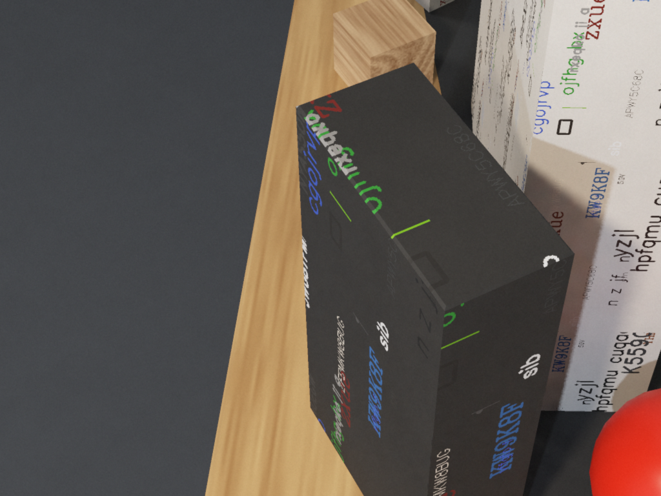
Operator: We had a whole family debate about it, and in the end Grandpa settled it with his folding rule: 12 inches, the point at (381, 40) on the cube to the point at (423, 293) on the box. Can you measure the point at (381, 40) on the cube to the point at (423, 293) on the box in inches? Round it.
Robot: 12 inches.
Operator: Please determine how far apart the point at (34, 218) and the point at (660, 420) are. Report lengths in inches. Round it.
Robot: 65 inches.
